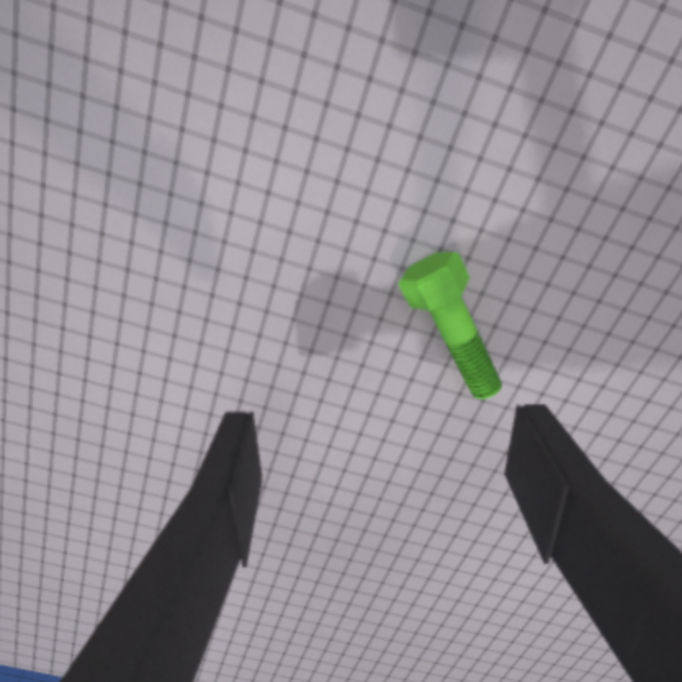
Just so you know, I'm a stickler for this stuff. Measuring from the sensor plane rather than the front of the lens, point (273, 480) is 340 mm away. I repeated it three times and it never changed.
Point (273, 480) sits 340 mm from the camera.
